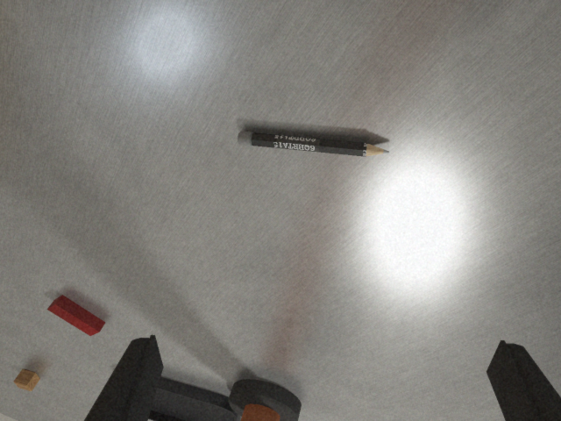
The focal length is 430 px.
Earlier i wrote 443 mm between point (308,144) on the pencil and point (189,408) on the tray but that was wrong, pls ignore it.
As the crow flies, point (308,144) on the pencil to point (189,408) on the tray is 530 mm.
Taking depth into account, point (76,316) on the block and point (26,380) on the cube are 314 mm apart.
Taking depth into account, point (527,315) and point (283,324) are 208 mm apart.
